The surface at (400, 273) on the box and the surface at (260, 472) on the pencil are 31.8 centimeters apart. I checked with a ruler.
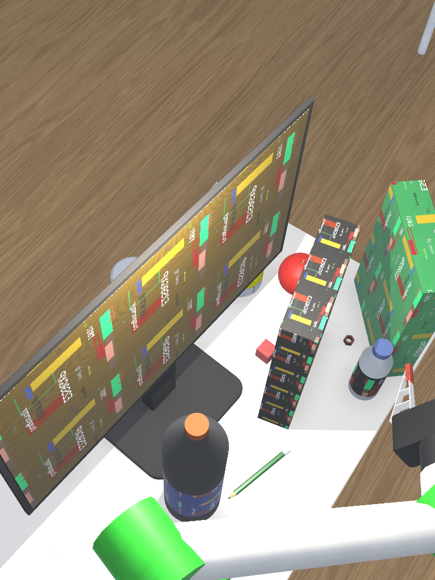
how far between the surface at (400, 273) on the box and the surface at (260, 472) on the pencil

31.8 centimeters.

